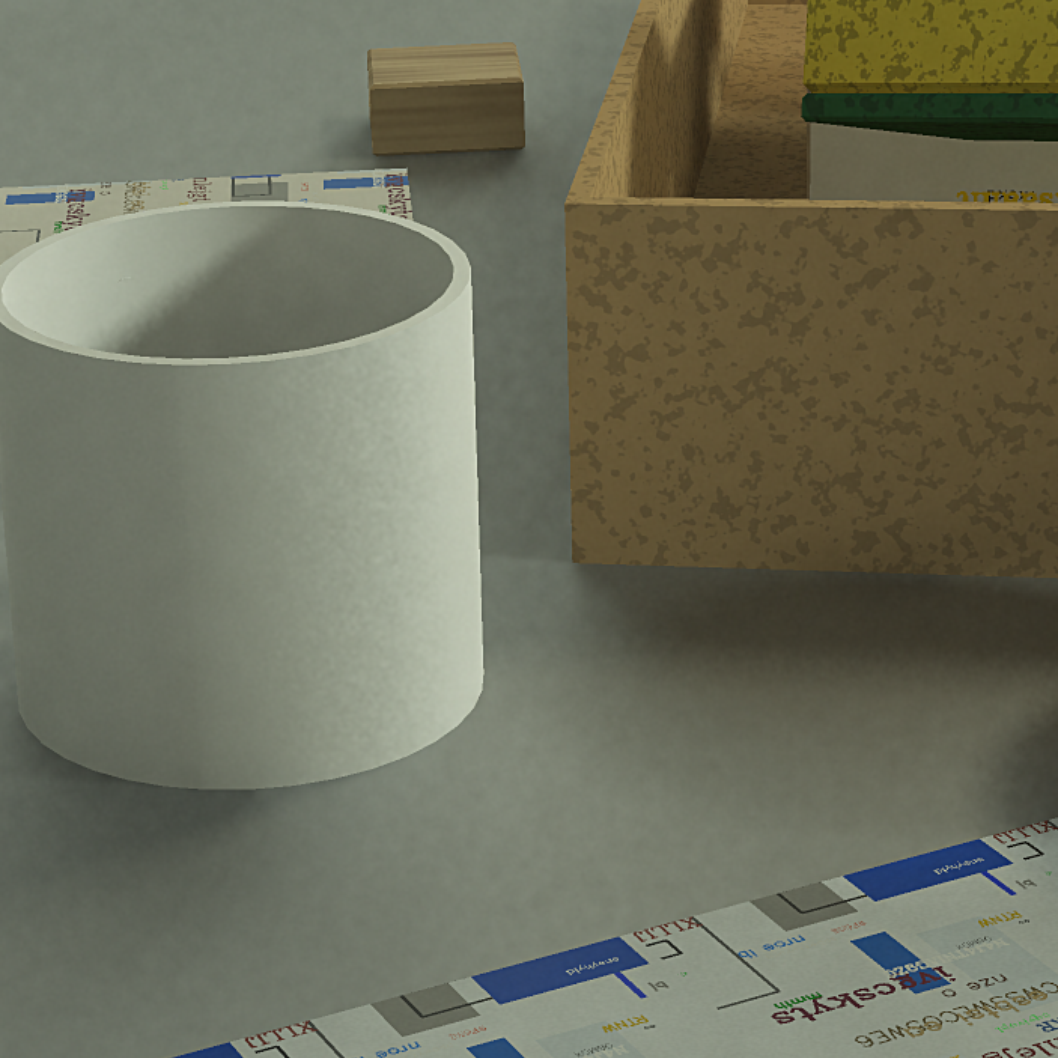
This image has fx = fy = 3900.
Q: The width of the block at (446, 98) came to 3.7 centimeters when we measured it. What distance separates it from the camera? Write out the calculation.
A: Real span = 3.7 cm, as given
Edge pixels: (368, 102), (523, 95)
Apparent span = √((523 − 368)² + (102 − 95)²) = 155 px
Distance from the camera = focal length × real span / apparent span = 3900 × 3.7 / 155 = 93.1 cm
